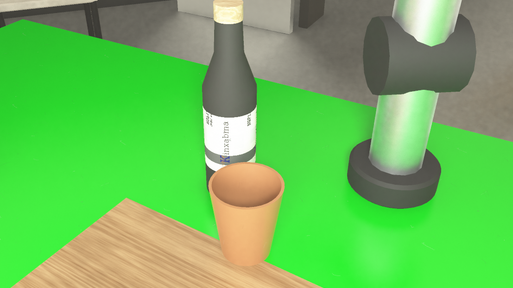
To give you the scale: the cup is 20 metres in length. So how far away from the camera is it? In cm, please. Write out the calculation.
20 metres can't be right, so I'll go by the picture.
Real span ≈ 10.3 cm
Edges: (229, 261), (251, 162)
Span in pixels = √((251 - 229)² + (261 - 162)²) = 101 px
Focal length ≈ 530 px
Depth = focal length · real span / span in pixels = 530 · 10.3 / 101 = 54.0 cm
